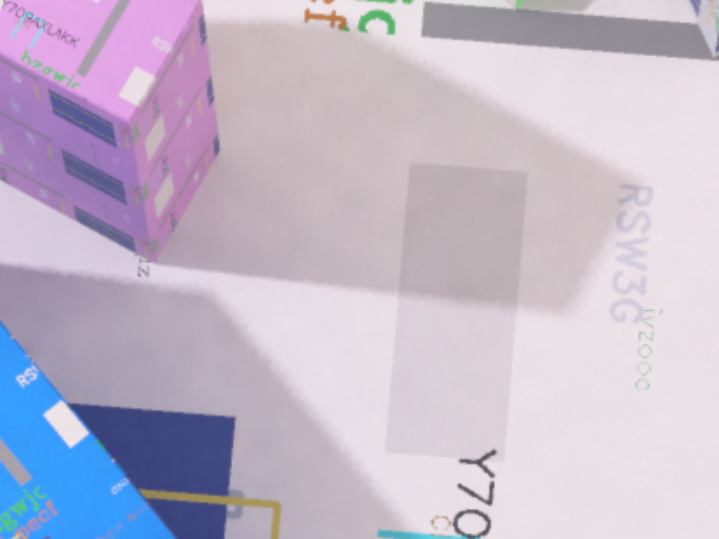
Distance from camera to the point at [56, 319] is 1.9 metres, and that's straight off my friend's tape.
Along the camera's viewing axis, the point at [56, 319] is 1.9 metres out.
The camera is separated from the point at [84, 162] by 1.8 metres.
